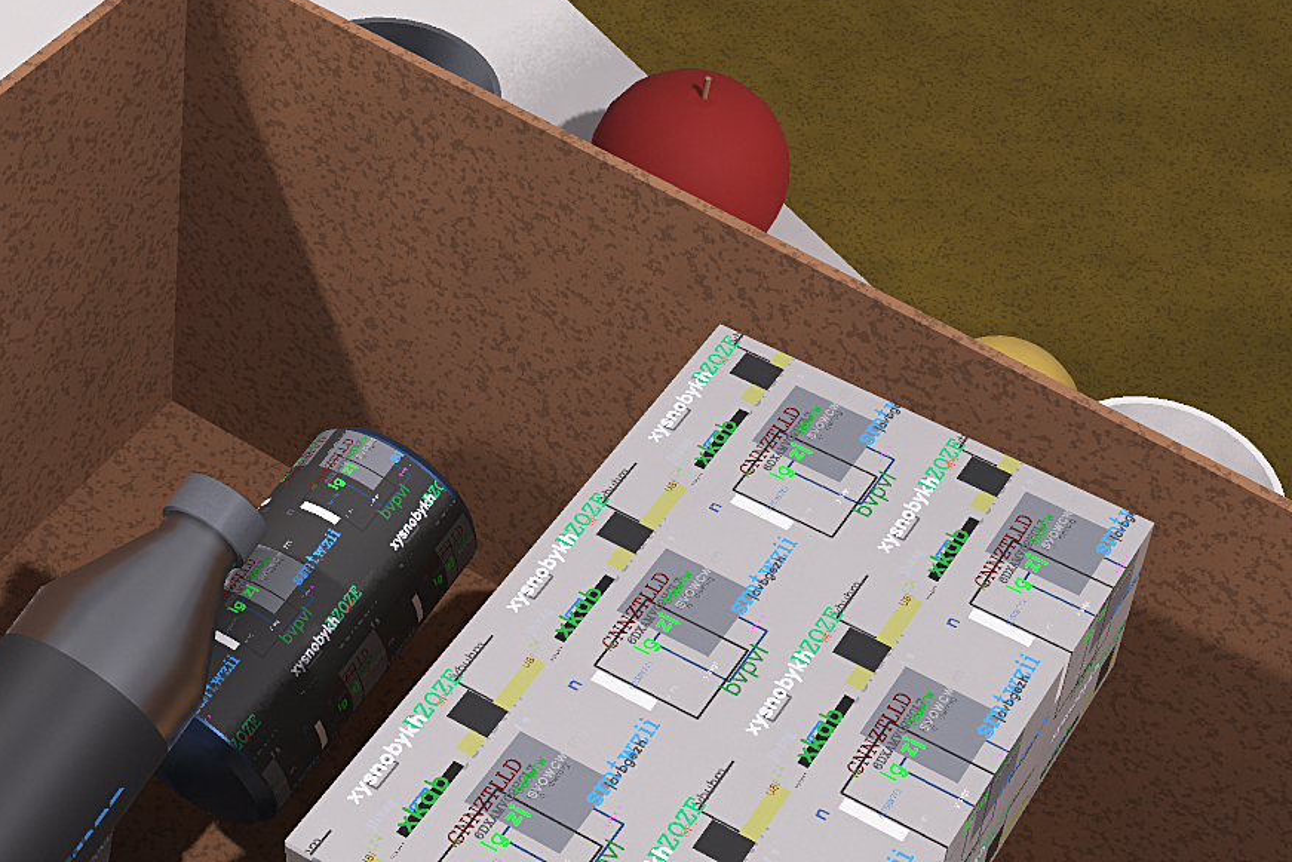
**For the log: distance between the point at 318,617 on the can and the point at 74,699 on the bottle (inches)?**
4.1 inches

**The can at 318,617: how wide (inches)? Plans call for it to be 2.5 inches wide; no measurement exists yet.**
2.3 inches

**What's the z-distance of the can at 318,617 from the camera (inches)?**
34 inches

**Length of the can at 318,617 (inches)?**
5.3 inches

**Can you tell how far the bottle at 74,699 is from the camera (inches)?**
30.8 inches

